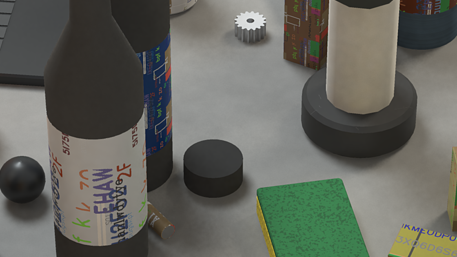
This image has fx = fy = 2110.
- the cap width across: 0.05 meters
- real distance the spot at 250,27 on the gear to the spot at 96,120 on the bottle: 0.38 meters
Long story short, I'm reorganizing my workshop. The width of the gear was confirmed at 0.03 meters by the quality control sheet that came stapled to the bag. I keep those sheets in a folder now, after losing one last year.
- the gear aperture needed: 0.03 meters
